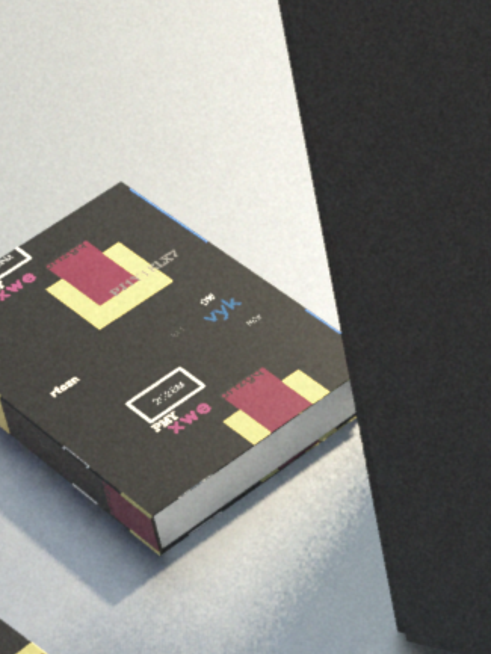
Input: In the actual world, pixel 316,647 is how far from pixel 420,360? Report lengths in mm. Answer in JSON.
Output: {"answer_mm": 182}
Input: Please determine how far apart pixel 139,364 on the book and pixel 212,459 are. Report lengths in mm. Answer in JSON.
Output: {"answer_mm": 76}
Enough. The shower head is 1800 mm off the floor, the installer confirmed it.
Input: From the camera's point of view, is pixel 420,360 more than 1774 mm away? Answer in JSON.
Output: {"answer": false}
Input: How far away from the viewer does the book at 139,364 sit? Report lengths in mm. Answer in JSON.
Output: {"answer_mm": 1360}
